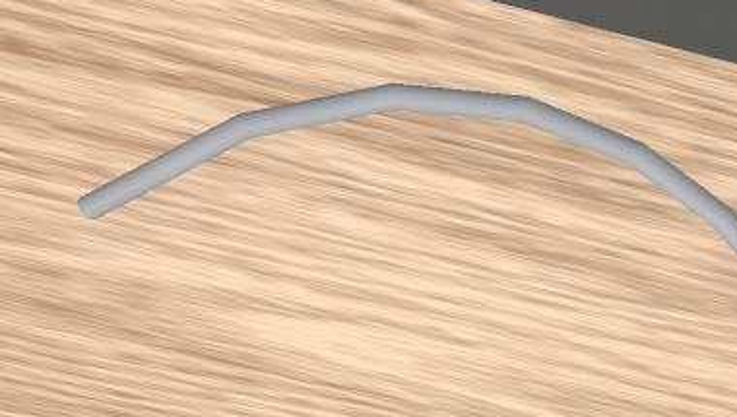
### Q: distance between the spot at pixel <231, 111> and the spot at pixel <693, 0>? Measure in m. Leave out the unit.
0.121

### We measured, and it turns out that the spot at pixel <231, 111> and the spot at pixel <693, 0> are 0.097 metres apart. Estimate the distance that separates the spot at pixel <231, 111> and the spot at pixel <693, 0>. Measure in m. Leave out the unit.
0.097

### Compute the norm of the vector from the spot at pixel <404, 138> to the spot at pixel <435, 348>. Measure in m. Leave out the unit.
0.046

